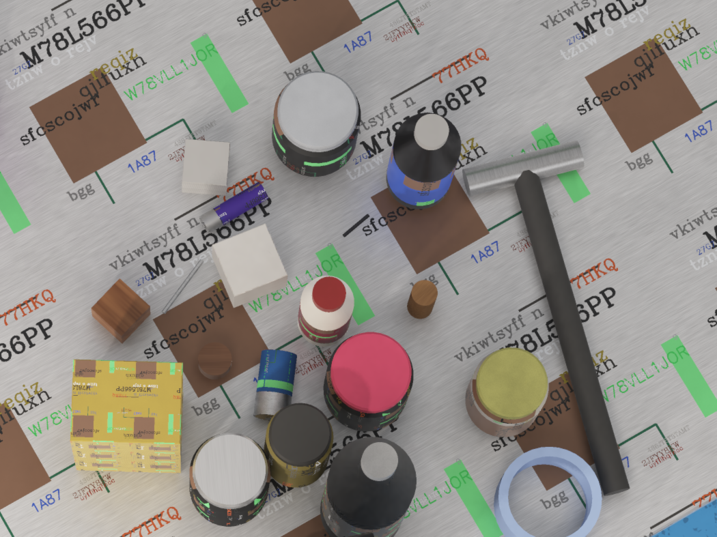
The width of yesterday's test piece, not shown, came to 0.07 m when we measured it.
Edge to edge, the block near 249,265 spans 0.06 m.
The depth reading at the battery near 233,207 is 3.09 m.
